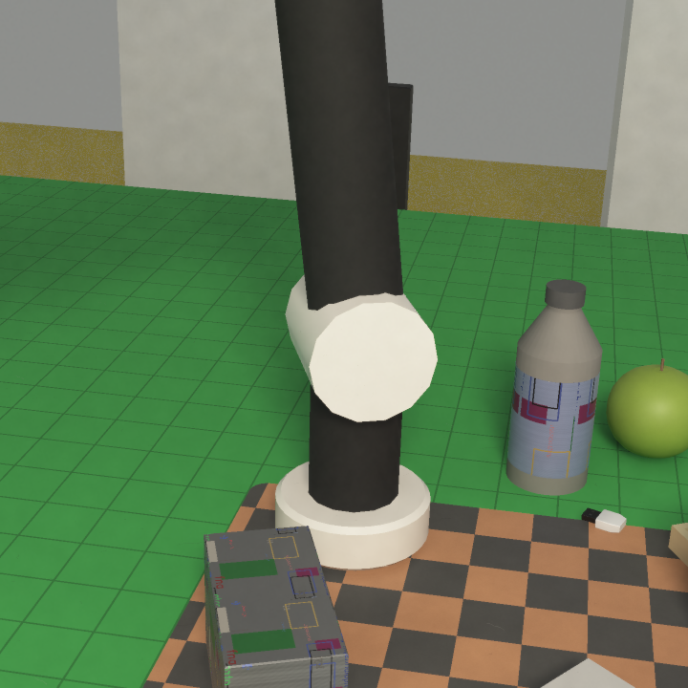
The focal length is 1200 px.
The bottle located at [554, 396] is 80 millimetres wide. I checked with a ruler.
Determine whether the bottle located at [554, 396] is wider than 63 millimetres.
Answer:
yes
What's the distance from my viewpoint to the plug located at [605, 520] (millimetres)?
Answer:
1130
